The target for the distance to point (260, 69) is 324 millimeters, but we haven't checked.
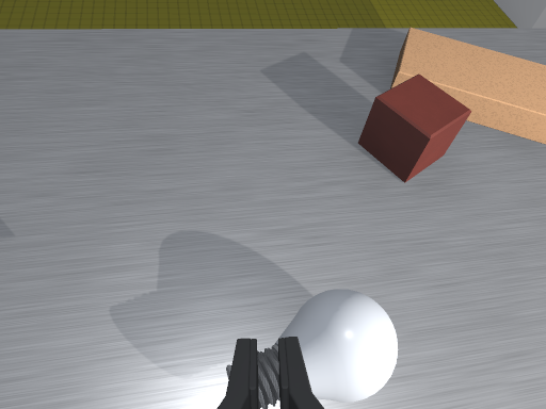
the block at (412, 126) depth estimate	286 millimeters.
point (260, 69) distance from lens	381 millimeters.
